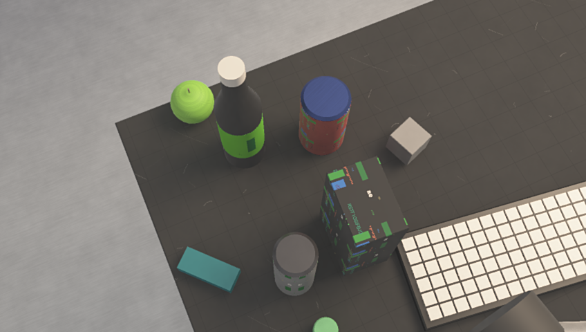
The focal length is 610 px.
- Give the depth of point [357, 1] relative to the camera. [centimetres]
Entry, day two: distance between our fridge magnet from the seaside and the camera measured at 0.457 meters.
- 170.7 centimetres
